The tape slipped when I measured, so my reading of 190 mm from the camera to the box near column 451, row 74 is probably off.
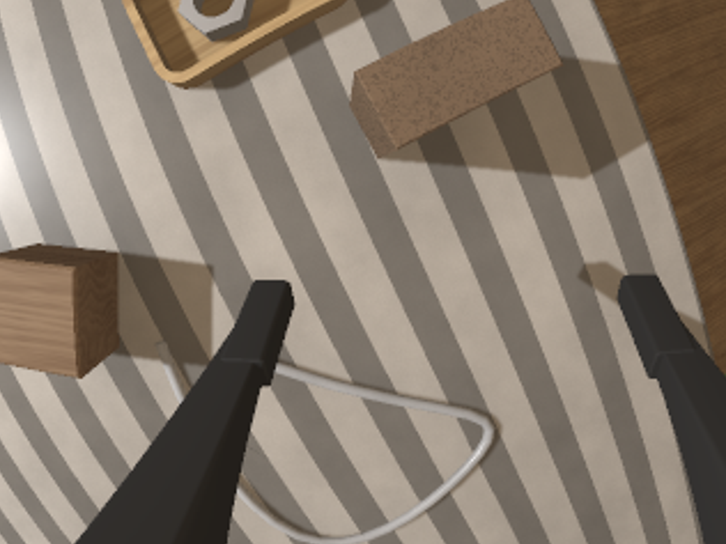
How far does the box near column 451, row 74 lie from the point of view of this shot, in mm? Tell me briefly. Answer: I'd say 167 mm.
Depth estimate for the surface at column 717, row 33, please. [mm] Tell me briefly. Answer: I'd estimate 1013 mm.
